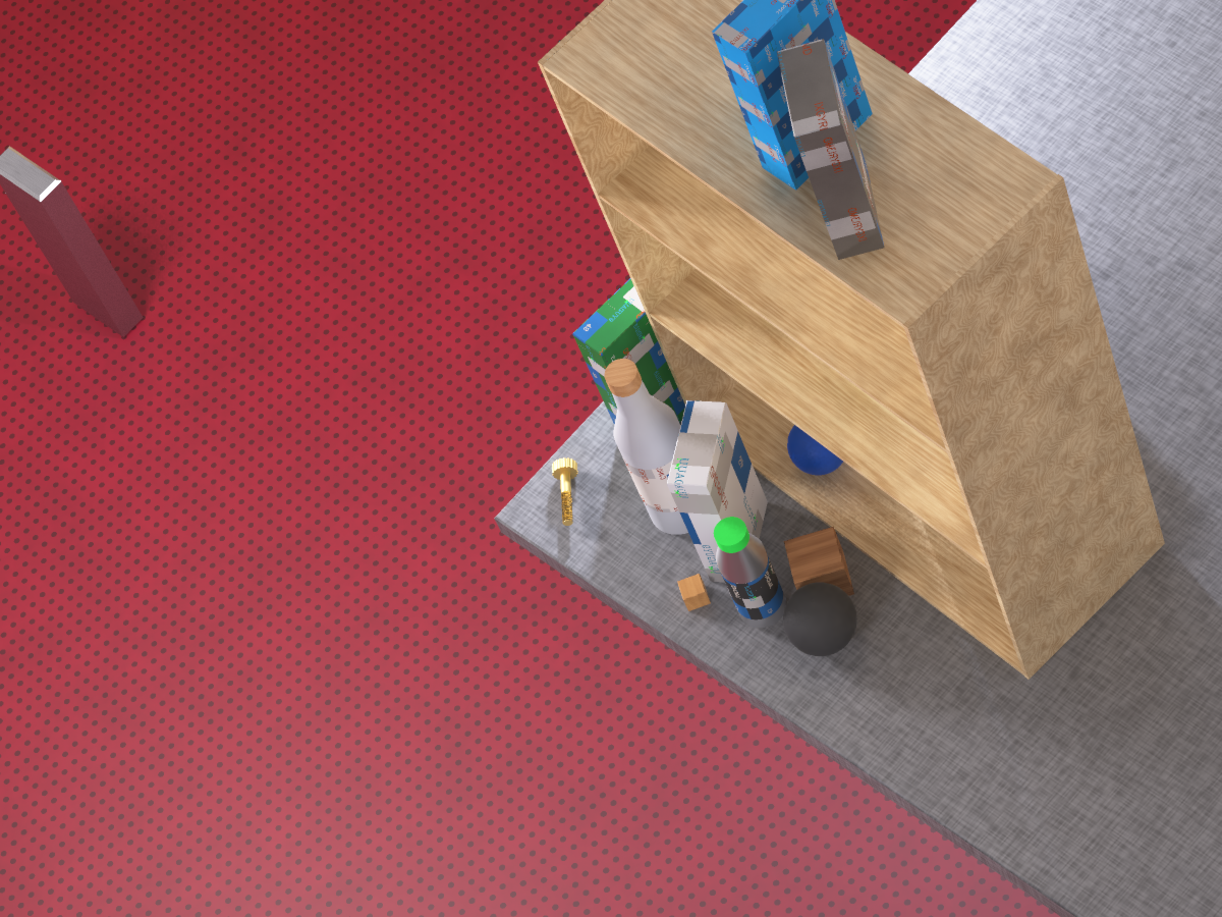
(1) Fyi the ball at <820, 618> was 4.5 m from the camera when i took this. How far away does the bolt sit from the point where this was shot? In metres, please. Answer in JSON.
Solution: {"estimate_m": 4.74}
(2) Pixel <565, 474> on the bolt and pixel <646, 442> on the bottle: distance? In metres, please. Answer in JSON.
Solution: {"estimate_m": 0.22}
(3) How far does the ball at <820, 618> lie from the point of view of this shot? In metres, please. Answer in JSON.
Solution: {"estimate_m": 4.5}
